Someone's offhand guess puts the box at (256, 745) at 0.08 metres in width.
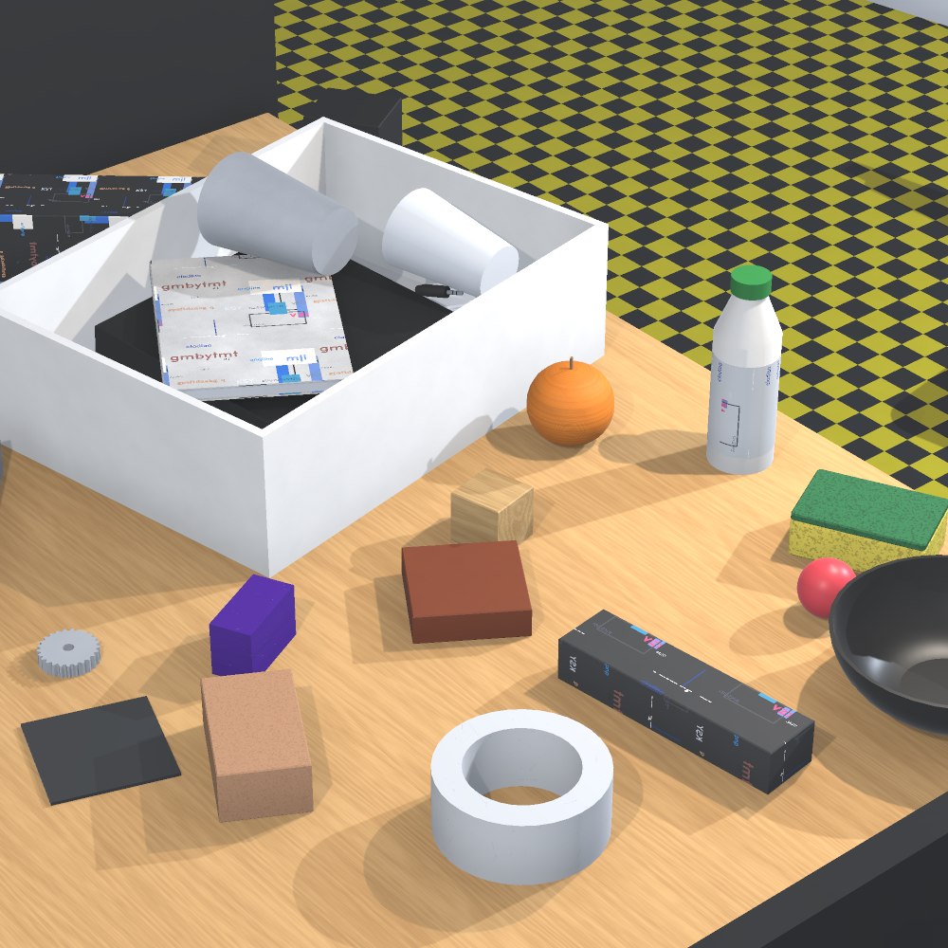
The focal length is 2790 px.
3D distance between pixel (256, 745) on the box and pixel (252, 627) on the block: 0.12 metres
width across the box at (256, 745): 0.06 metres
